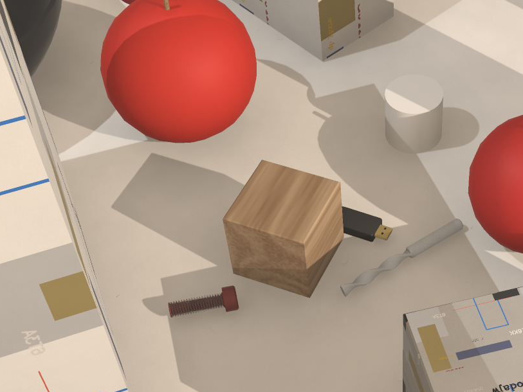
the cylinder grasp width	3.1 cm.
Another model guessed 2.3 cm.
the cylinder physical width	3.1 cm.
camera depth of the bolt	51.7 cm.
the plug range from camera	55 cm.
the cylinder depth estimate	56.7 cm.
